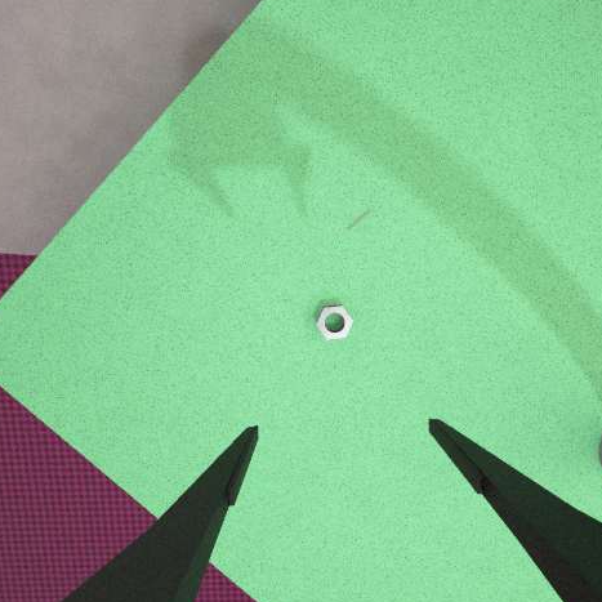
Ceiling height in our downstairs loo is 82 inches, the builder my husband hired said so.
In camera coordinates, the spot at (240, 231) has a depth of 16 inches.
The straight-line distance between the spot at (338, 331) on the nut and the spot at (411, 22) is 14 inches.
